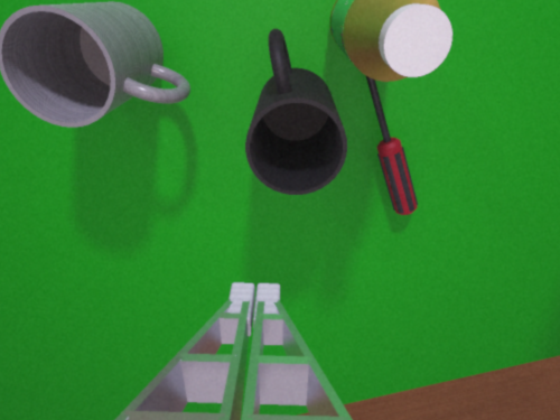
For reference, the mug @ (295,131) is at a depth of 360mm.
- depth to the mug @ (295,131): 360mm
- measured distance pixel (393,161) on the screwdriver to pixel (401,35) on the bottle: 187mm
